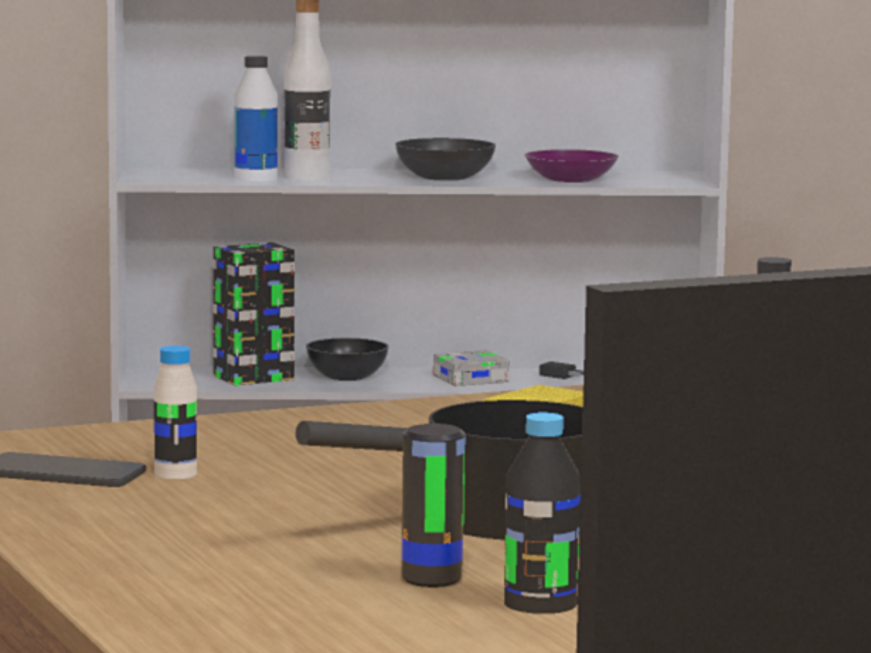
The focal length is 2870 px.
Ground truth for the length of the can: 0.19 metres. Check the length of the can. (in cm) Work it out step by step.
True size ≈ 19.0 cm (given)
There's nothing to calculate: the length is 19.0 cm.
